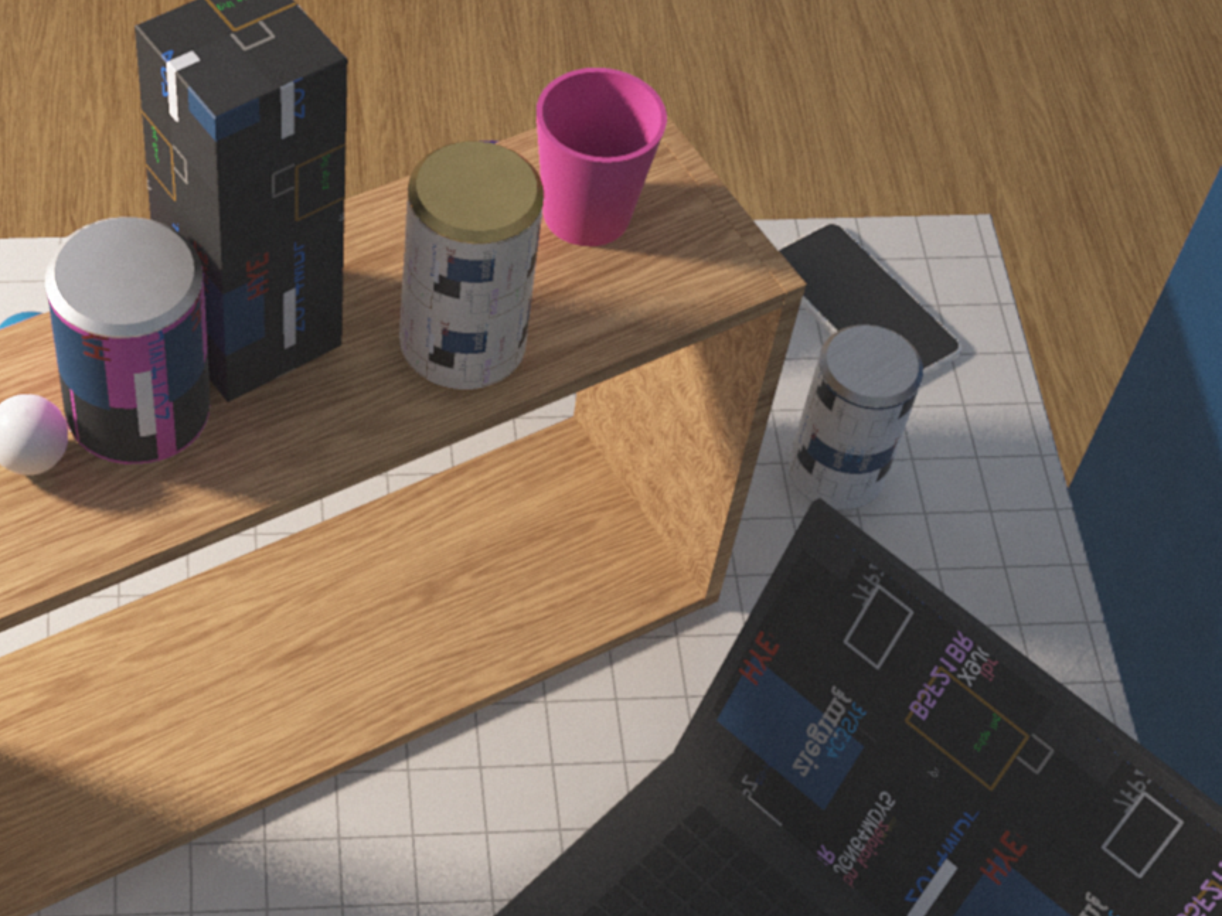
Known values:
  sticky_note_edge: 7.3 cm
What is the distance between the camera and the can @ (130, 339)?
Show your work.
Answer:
Real span ≈ 12.4 cm
Edges: (117, 219), (144, 464)
Span in the image = √((144 − 117)² + (464 − 219)²) = 246 px
Focal length ≈ 2280 px
Depth = focal length × real span ÷ span in the image = 2280 × 12.4 ÷ 246 = 114.9 cm
